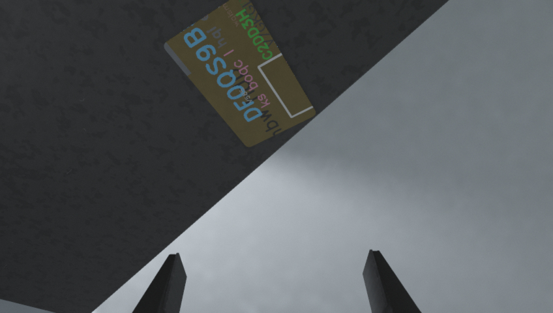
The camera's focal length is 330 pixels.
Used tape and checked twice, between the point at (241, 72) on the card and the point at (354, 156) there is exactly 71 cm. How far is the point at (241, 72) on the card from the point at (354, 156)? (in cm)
71 cm
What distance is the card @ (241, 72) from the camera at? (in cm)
15 cm
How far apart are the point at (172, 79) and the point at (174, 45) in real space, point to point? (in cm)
1.7 cm
